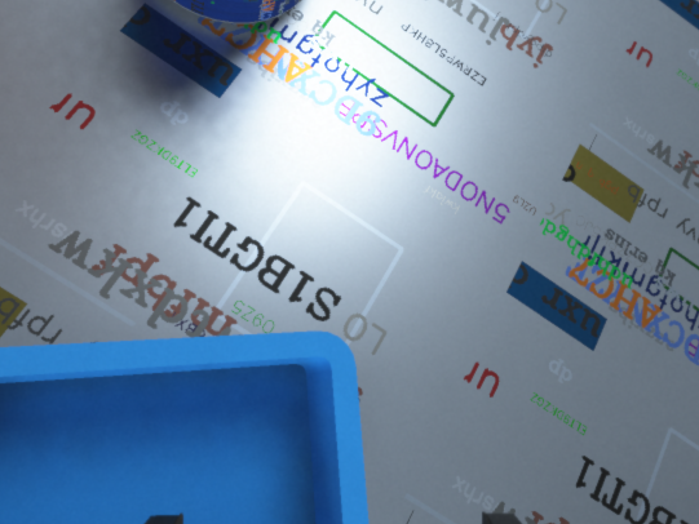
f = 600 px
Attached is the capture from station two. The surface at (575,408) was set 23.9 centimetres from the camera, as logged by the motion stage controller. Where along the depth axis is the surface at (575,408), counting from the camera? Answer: 23.9 centimetres from the camera.
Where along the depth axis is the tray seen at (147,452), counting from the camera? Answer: Depth: 19.1 centimetres.
